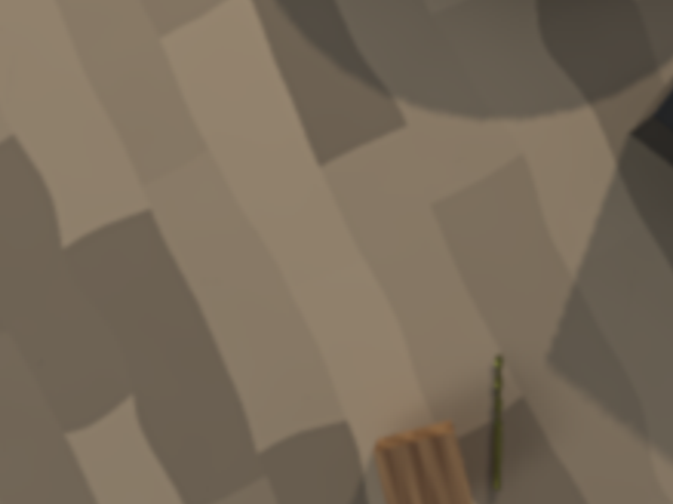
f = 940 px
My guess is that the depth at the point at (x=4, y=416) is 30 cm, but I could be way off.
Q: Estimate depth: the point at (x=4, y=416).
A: 35.9 cm
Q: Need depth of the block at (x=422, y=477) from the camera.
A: 31.5 cm
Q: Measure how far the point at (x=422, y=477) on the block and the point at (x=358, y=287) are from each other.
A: 7.4 cm
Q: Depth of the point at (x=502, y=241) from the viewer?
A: 34.3 cm
